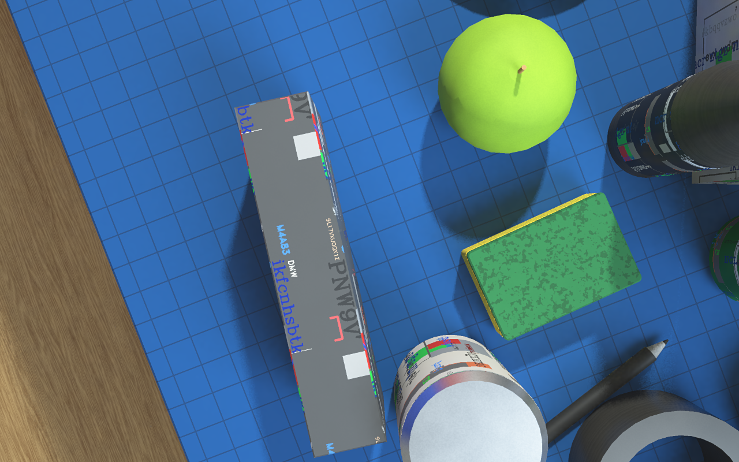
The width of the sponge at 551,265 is 0.062 m.
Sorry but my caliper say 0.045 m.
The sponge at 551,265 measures 0.045 m across.
